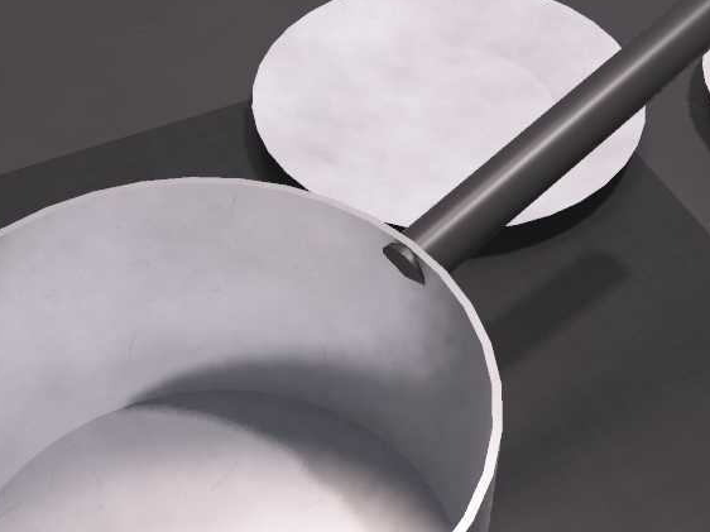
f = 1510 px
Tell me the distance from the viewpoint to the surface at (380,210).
Roughly 66.8 cm.
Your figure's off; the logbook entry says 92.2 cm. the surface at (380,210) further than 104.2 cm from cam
No.
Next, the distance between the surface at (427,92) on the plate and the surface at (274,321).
Roughly 28.2 cm.
